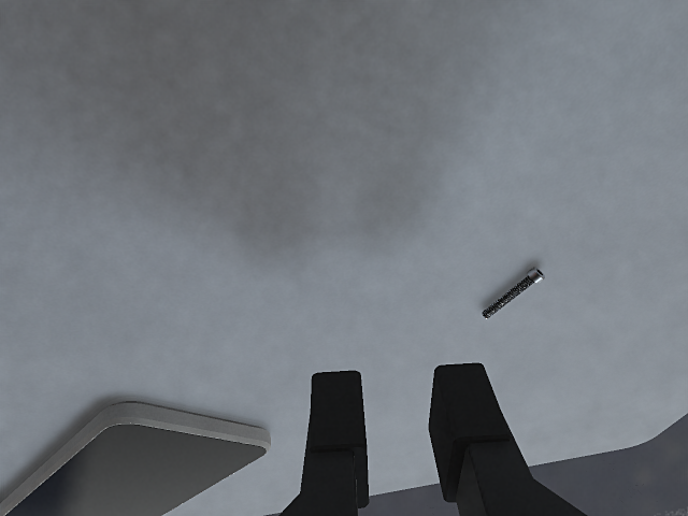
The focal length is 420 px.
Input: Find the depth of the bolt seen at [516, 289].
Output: ~0.132 m
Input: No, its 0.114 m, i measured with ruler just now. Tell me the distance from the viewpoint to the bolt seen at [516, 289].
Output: 0.114 m
